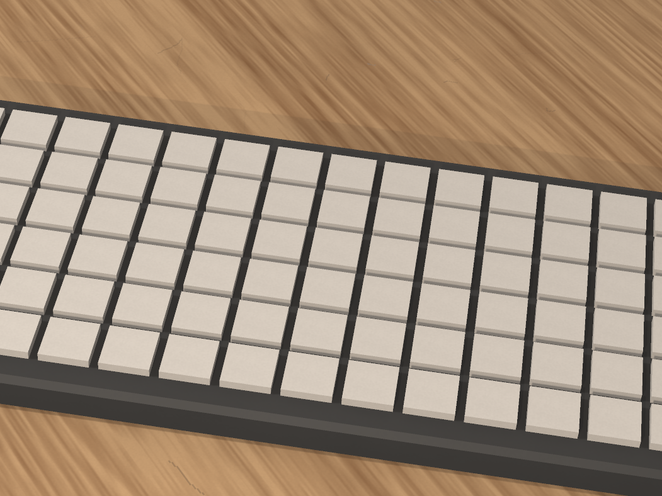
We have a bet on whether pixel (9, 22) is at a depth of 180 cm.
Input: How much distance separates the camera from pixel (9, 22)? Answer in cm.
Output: 70.2
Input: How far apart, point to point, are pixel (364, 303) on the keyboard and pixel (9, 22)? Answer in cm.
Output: 21
